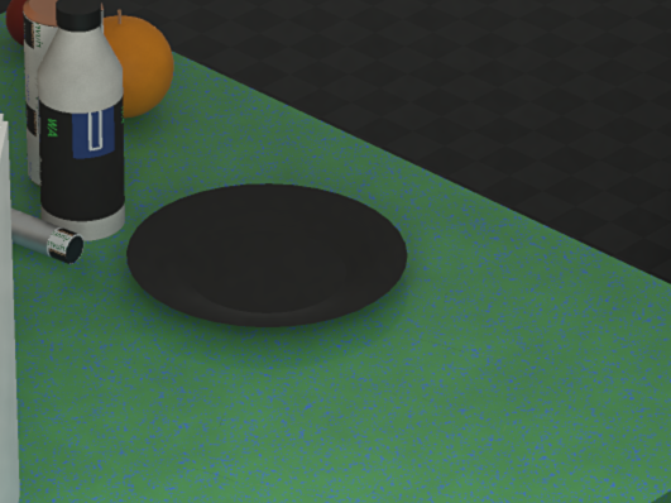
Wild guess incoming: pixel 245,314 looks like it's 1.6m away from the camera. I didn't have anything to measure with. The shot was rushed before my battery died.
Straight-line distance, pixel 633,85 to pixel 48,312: 1.9m.
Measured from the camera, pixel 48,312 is 2.7m away.
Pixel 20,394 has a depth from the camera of 2.6m.
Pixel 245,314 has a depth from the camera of 2.7m.
